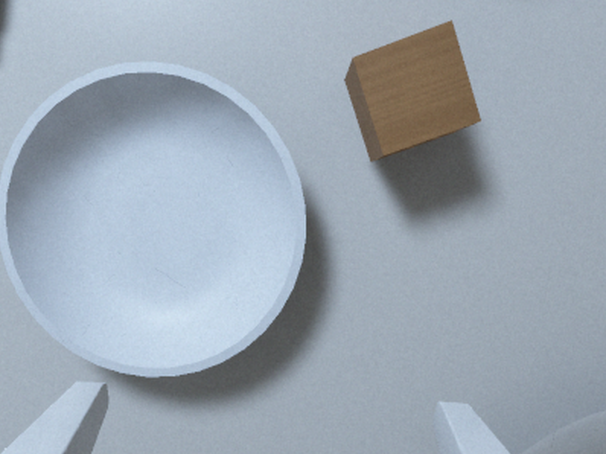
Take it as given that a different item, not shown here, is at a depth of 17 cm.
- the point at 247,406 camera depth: 18.6 cm.
